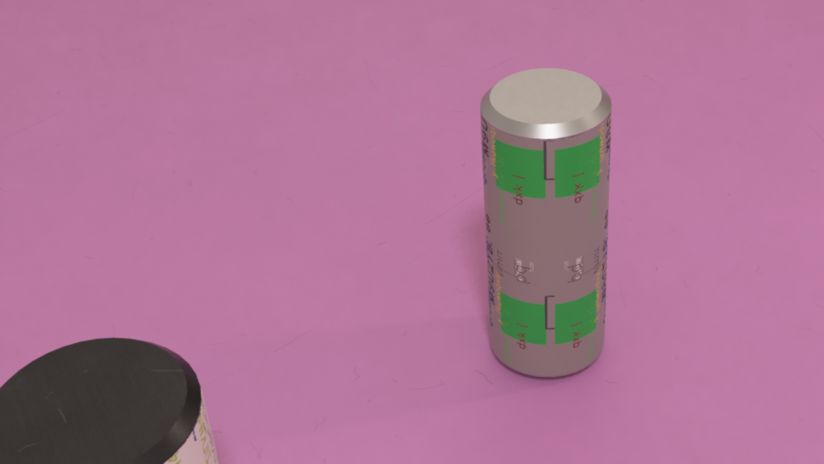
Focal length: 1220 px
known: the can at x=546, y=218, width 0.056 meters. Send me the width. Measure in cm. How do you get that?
Real size = 5.6 cm (from the question)
No estimate is needed, so the answer is 5.6 cm.
